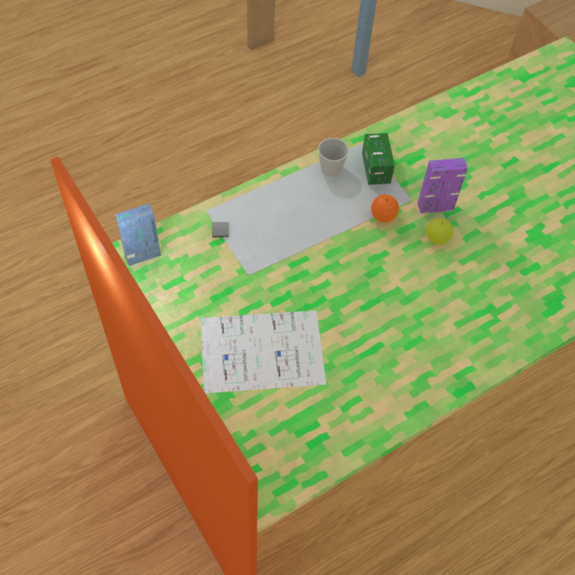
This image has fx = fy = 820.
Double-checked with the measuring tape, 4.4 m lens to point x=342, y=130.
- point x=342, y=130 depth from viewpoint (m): 4.4
